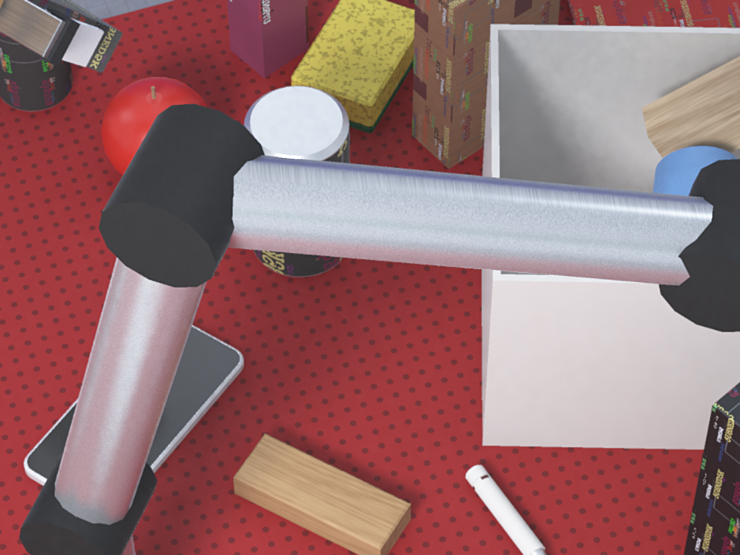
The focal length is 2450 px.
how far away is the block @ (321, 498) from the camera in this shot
Maybe 1.49 m.

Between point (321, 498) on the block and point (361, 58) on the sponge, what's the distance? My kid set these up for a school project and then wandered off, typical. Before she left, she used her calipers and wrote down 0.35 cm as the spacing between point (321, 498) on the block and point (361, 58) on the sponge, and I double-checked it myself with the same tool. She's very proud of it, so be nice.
About 0.35 m, going by the photo. Is 0.35 cm a typo?

